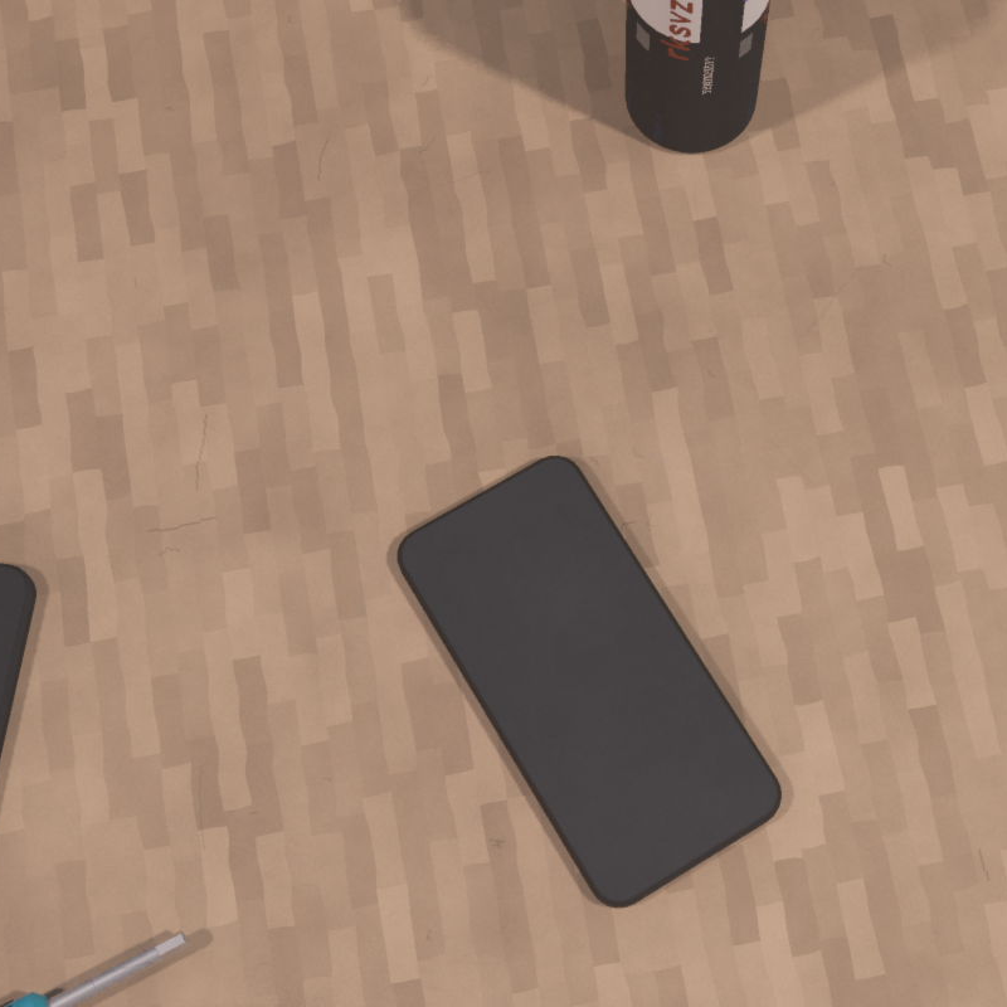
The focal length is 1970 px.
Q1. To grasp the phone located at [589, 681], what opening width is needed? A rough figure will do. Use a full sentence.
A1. The physical width of the phone located at [589, 681] comes out to 0.08 meters.

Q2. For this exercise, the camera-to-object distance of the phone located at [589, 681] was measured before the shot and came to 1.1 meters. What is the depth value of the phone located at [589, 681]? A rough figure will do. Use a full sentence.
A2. Measured from the camera, the phone located at [589, 681] is 1.1 meters away.

